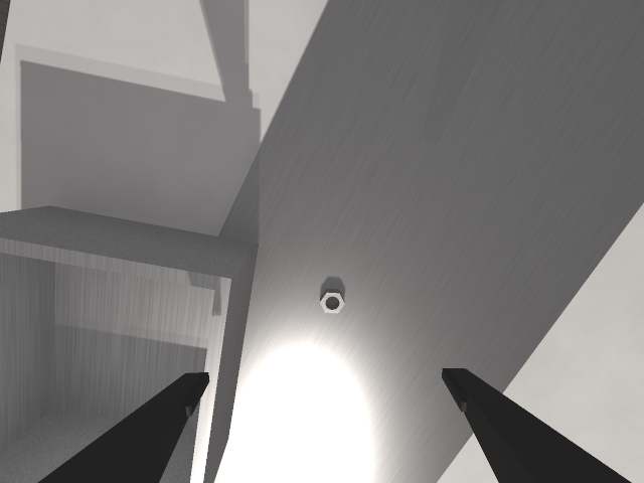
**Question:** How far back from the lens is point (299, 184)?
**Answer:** 184 millimeters.

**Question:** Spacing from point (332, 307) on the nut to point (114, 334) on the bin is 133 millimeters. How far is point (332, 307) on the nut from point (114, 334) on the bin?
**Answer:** 133 millimeters.

